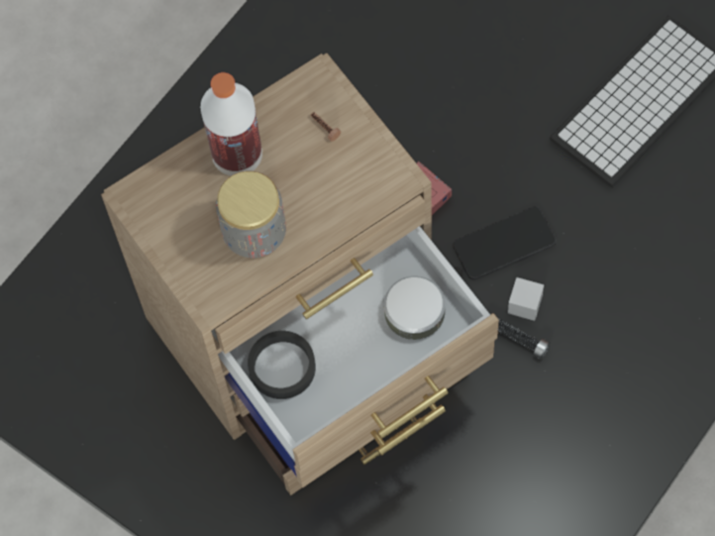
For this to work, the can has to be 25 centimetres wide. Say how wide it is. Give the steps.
Depth ≈ 264.4 cm
Opposite edges: (384, 308), (445, 308)
Size in the image = 445 − 384 = 61 px
Focal length ≈ 1920 px
Actual size = depth × size in the image / focal length = 264.4 × 61 / 1920 = 8.4 cm
